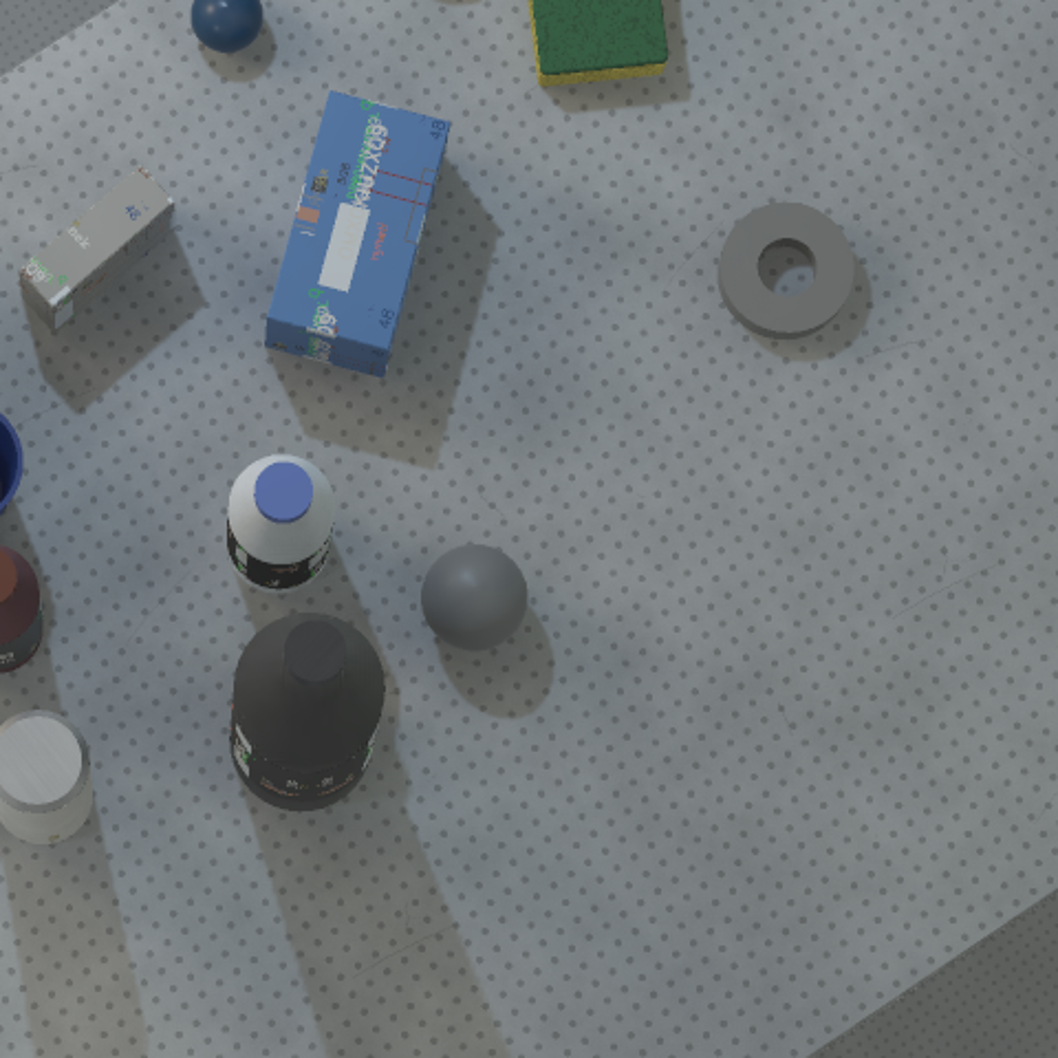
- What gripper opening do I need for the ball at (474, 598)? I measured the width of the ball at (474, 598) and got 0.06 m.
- 0.06 m
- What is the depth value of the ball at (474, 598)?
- That's 3.26 m.
